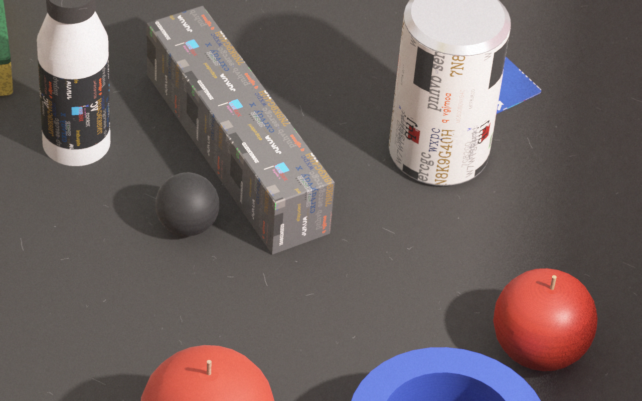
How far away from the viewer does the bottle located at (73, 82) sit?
Approx. 127.6 cm
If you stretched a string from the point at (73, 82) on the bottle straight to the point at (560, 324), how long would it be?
Approx. 33.6 cm
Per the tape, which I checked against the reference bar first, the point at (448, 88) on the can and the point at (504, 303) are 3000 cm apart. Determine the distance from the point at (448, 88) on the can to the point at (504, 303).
About 14.4 cm, going by the photo. Is 3000 cm a typo?
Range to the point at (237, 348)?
Approx. 123.3 cm
